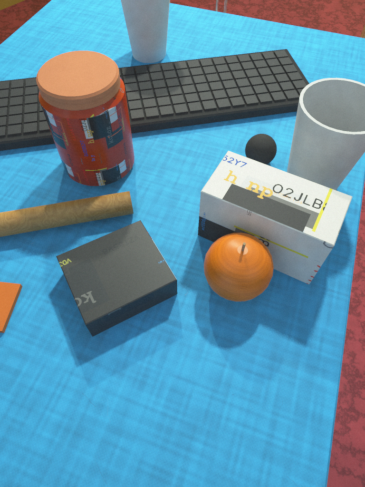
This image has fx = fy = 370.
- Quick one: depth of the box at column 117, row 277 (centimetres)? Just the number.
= 32.8
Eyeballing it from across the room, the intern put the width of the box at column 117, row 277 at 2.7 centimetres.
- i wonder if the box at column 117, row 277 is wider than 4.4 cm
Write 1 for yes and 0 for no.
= 1
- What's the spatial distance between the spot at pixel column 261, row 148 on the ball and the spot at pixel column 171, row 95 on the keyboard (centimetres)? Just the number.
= 15.8
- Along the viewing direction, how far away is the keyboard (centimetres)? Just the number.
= 49.4
